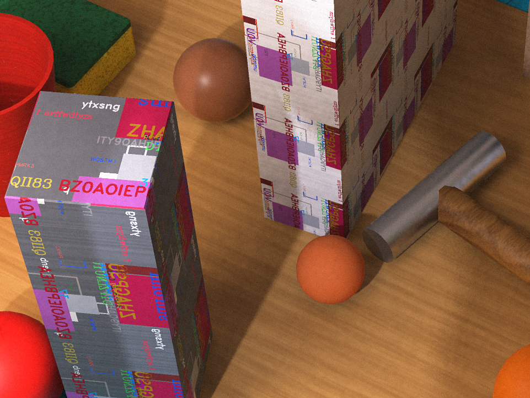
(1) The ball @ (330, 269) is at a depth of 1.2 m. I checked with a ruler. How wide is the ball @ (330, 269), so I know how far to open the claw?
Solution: Around 0.05 m.
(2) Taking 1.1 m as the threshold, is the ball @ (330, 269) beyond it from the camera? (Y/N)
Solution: Y.
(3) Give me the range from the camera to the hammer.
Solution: Around 1.23 m.
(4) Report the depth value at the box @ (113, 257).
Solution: Around 1 m.
